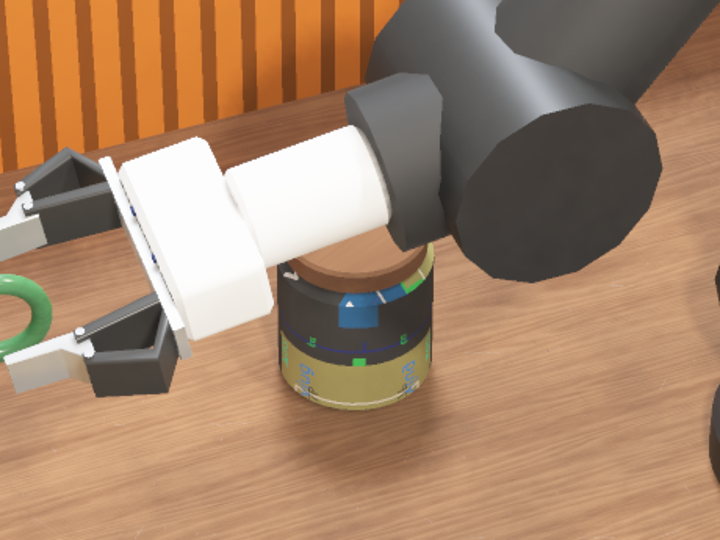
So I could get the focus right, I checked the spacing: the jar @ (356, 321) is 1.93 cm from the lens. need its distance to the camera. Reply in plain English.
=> About 1.93m, going by the photo. Is 1.93 cm a typo?
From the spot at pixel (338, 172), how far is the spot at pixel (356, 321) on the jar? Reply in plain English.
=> About 0.3m apart.
